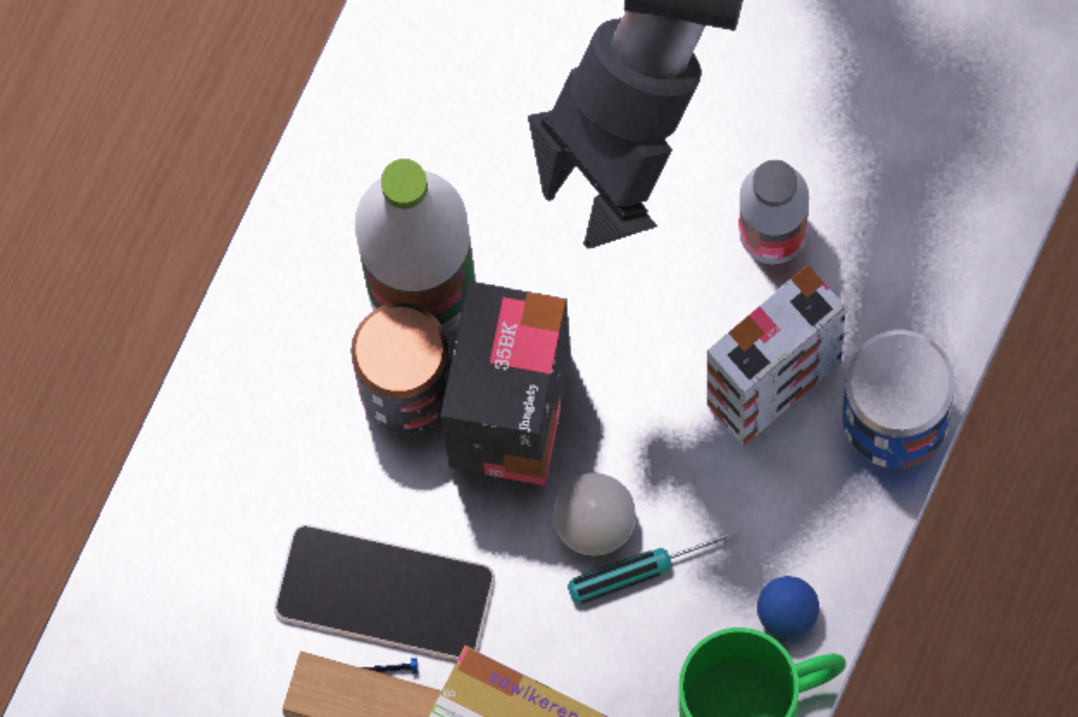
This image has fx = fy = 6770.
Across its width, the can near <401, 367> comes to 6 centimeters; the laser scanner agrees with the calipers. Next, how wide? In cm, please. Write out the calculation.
Real size: about 6.0 cm (from the question)
No estimate is needed, so the answer is 6.0 cm.
